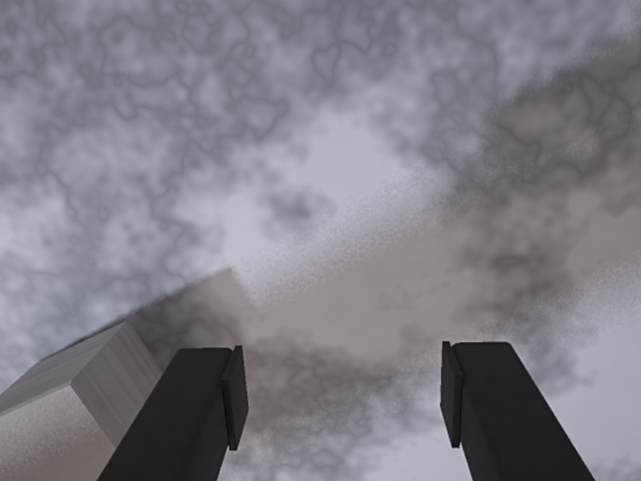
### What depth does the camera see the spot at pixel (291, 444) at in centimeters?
About 22.8cm.

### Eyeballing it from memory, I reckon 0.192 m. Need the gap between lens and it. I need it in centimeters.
About 22.8cm.

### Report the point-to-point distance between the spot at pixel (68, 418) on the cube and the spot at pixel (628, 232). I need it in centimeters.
About 21.3cm.

